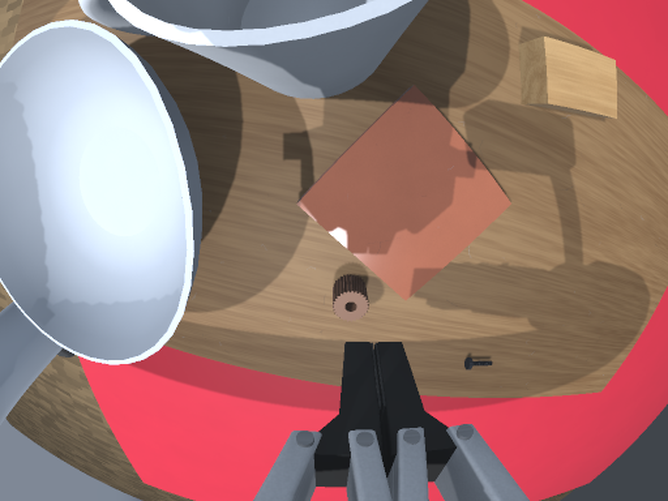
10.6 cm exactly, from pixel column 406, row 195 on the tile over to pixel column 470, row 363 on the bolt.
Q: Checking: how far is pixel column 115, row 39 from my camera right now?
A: 5.5 cm
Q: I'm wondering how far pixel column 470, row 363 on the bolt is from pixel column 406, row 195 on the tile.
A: 10.6 cm
